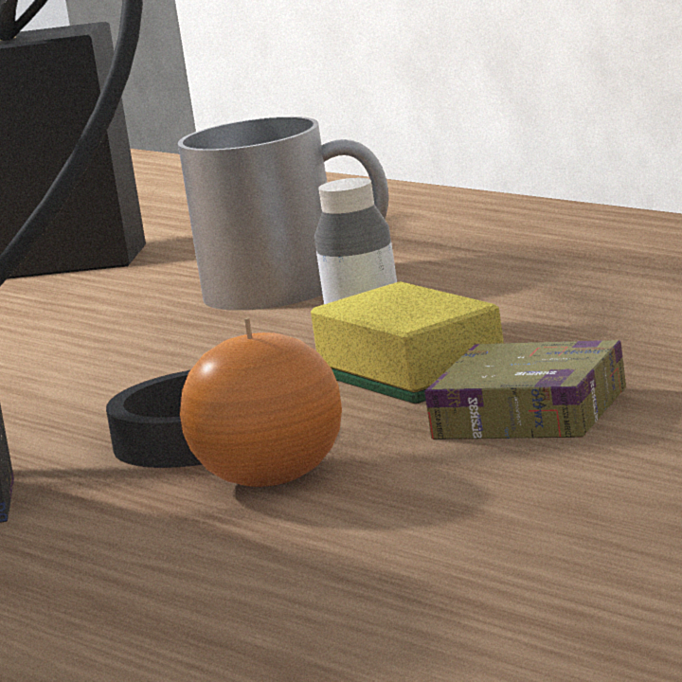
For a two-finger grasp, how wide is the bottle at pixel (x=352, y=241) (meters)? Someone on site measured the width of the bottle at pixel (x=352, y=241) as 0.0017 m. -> It looks closer to 0.04 m, so I'd double-check that 0.0017 m.
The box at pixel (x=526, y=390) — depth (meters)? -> Somewhere near 1.36 m.
